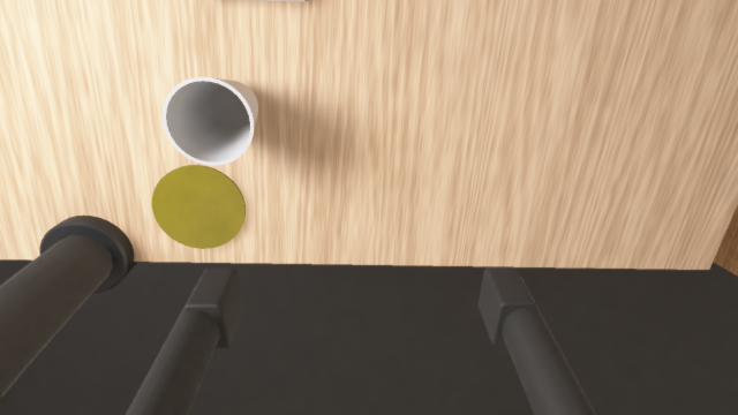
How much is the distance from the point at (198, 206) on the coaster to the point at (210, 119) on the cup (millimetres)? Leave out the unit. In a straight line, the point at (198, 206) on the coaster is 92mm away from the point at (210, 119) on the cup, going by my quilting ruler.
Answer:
92
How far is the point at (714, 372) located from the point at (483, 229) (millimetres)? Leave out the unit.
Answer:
1807
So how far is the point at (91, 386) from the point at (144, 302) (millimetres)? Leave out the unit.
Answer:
388
